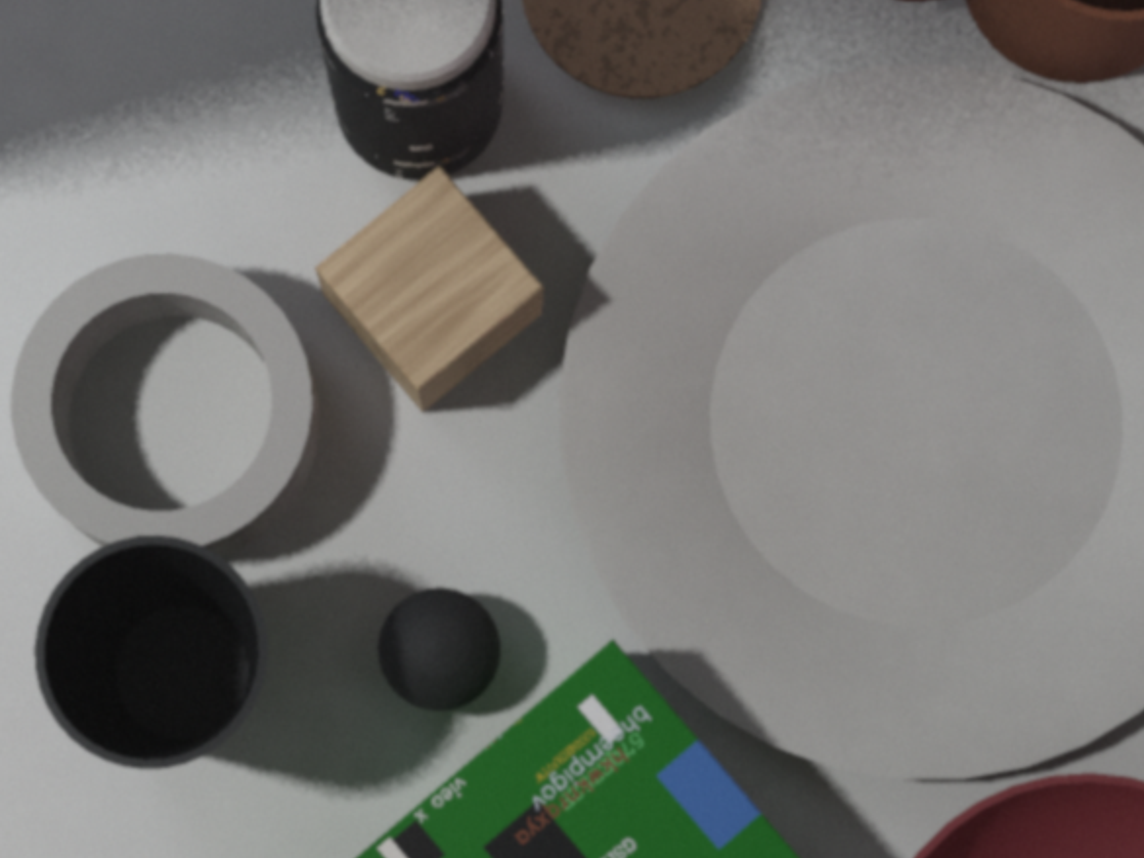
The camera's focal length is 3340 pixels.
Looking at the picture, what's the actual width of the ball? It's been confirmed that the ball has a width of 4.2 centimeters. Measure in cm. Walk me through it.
True size ≈ 4.2 cm (given)
So the width is 4.2 cm.
